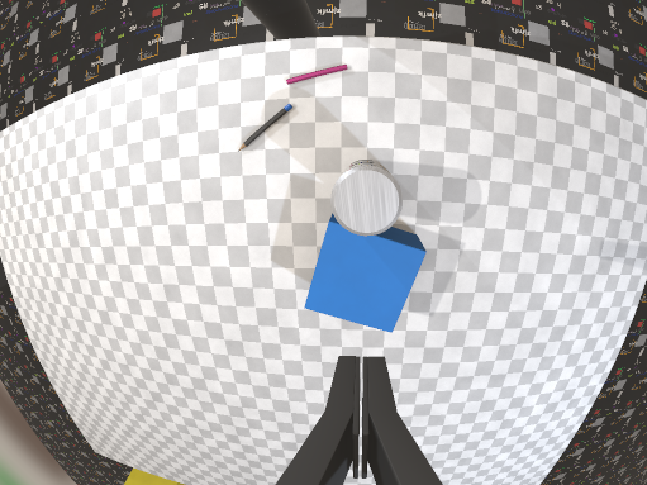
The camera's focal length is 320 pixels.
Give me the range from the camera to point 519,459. 54 cm.
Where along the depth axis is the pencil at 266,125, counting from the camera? 38 cm.
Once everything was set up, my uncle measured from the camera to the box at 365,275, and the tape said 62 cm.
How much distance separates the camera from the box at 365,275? 62 cm.
